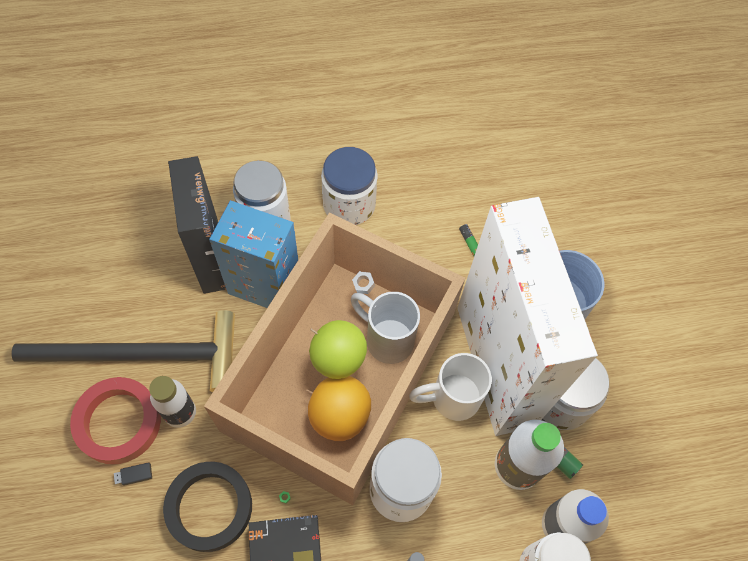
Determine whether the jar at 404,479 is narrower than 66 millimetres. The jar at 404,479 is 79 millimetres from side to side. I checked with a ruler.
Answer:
No
